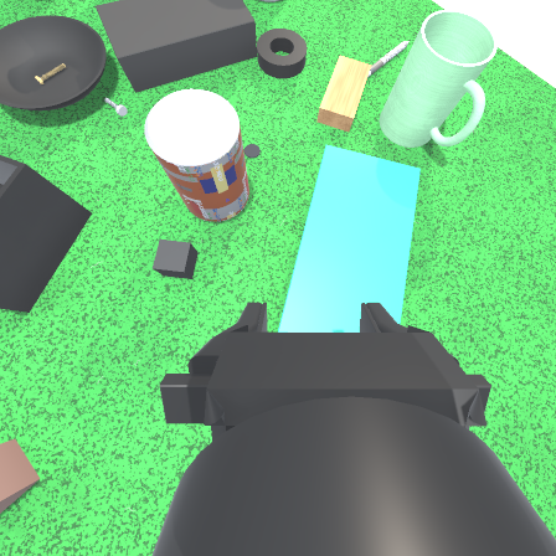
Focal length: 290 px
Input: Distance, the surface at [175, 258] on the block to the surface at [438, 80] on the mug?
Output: 30.6 cm or so.
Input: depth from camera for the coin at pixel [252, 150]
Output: Its depth is about 33.8 cm.
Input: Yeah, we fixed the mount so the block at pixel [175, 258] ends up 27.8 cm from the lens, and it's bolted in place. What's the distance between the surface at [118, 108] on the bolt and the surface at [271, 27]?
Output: 24.4 cm
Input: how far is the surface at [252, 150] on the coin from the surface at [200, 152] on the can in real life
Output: I get 14.1 cm.
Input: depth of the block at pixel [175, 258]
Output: 27.8 cm from the camera.
